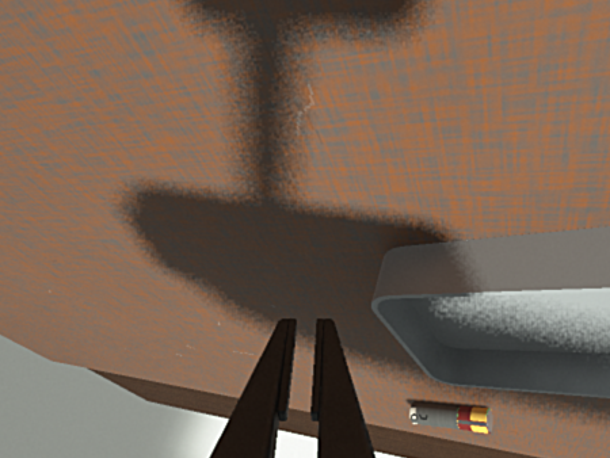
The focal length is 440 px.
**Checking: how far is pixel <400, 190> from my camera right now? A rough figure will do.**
About 13 centimetres.

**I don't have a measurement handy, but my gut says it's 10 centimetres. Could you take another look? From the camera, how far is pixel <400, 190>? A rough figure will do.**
Close to 13 centimetres.

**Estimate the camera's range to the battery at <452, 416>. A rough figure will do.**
Depth: 26 centimetres.

